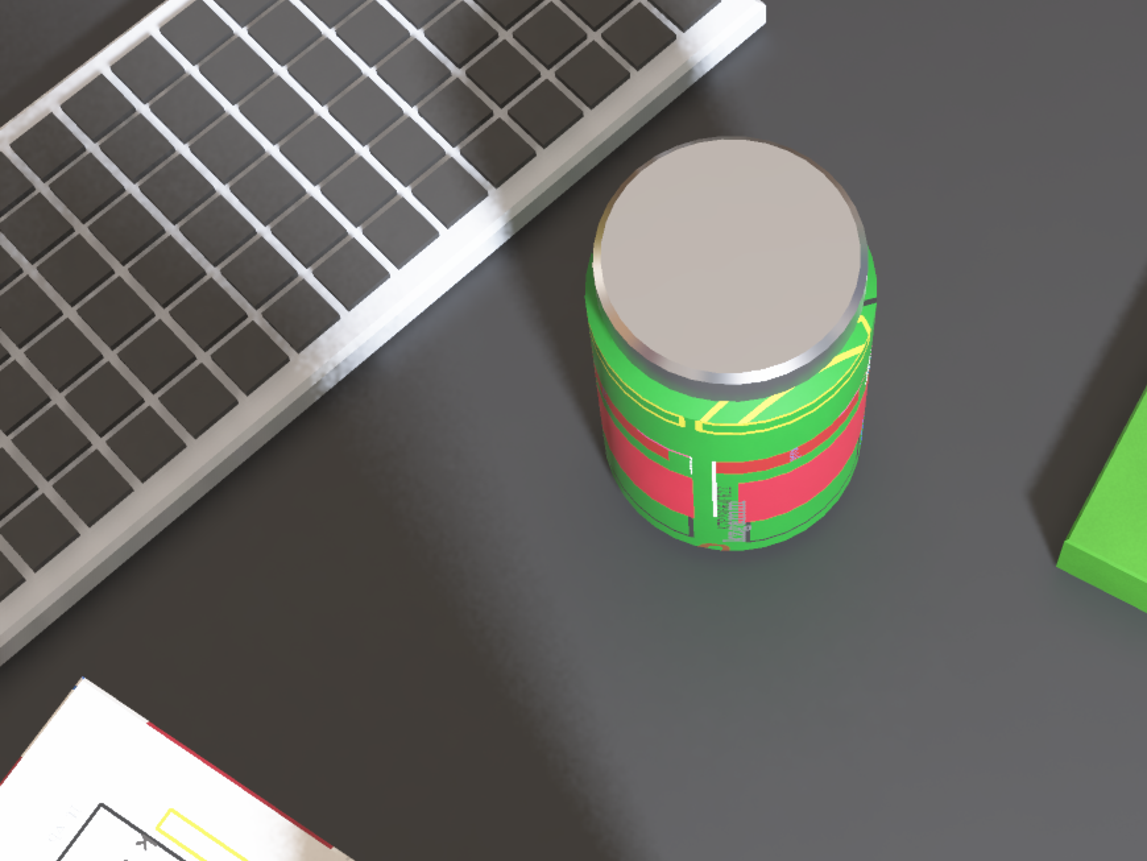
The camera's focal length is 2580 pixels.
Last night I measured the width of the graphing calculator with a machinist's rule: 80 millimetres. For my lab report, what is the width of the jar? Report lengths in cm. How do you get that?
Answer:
Depth: about 64.0 cm
Endpoints: (591, 343), (872, 343)
Span in pixels = 872 - 591 = 281 px
Physical span = depth * span in pixels / focal length = 64.0 * 281 / 2580 = 7.0 cm
